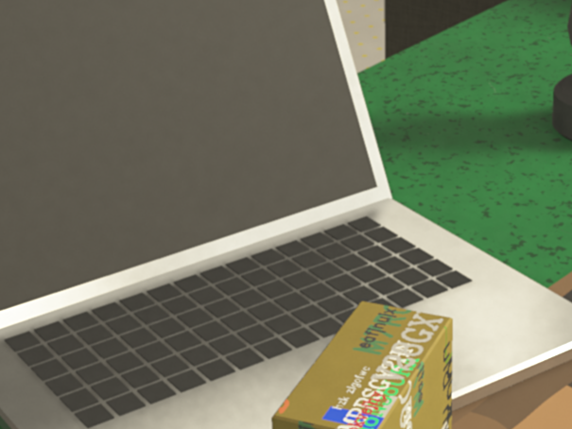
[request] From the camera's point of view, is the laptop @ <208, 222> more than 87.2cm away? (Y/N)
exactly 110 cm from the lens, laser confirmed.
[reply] Y
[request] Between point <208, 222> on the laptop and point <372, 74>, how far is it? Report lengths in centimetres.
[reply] 42.4cm
